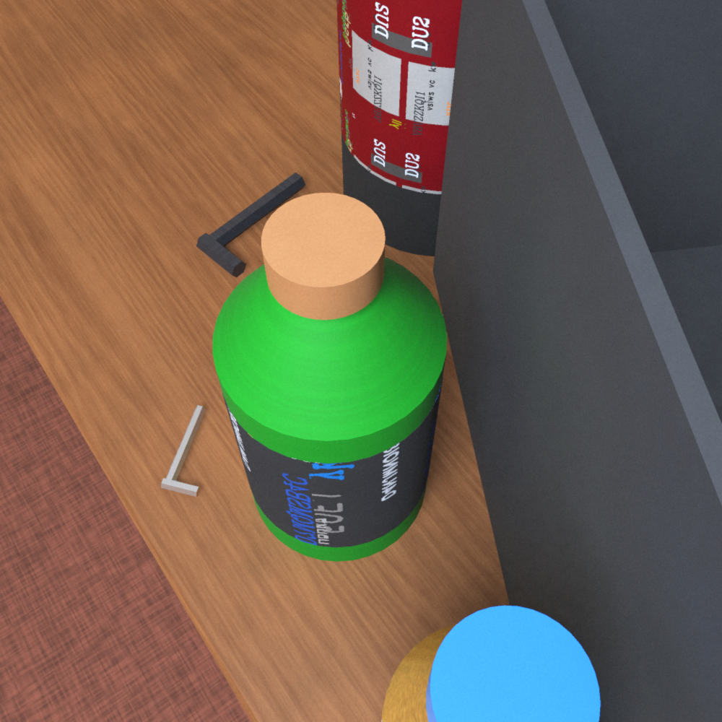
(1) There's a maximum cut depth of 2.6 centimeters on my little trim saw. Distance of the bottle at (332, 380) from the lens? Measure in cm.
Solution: around 20.9 centimeters
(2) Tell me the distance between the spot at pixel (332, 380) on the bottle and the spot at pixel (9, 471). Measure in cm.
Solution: around 95.4 centimeters
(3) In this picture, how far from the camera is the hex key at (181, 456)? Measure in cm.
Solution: around 31.5 centimeters
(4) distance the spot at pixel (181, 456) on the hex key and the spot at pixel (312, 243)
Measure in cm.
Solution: around 14.6 centimeters
